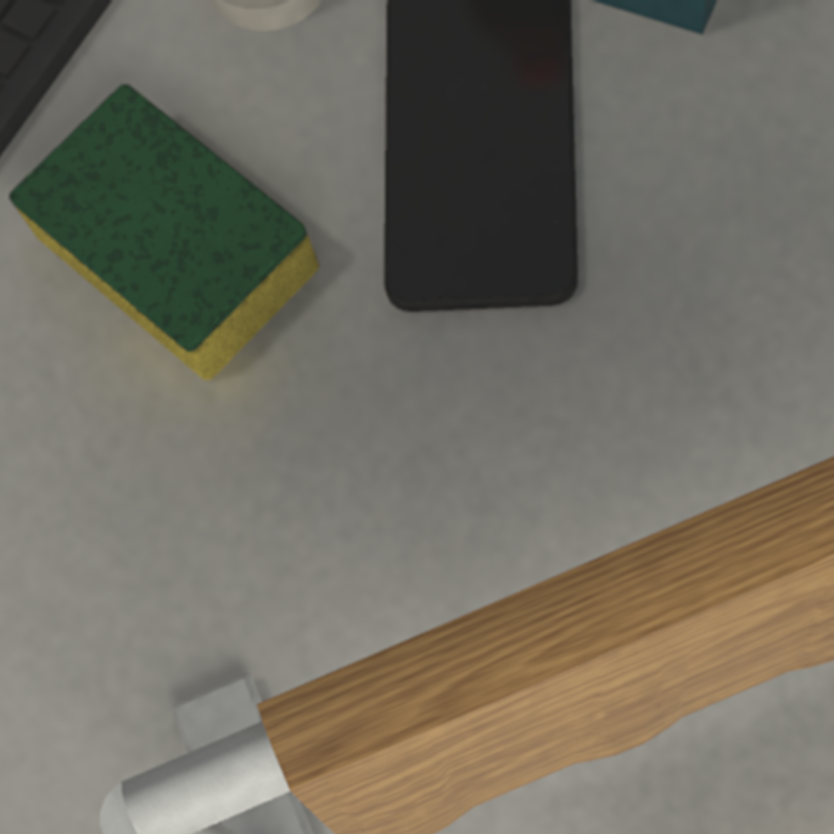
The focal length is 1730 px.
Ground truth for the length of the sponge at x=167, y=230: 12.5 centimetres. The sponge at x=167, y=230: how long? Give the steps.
Actual size ≈ 12.5 cm (your figure)
No estimate is needed, so the answer is 12.5 cm.
